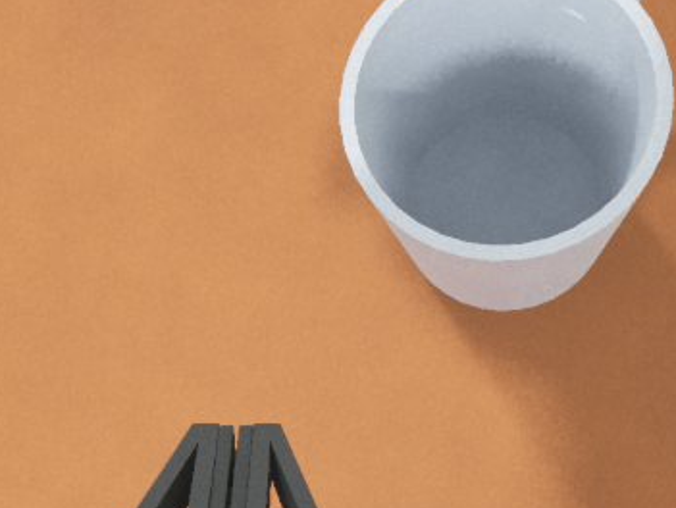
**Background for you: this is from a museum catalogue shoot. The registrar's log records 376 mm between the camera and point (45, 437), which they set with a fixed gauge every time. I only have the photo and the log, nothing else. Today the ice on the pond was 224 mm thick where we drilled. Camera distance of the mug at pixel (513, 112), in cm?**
About 34.9 cm

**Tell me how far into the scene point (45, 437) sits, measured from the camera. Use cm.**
37.6 cm

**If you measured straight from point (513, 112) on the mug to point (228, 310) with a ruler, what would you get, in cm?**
About 14.6 cm

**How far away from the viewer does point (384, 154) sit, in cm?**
About 28.5 cm

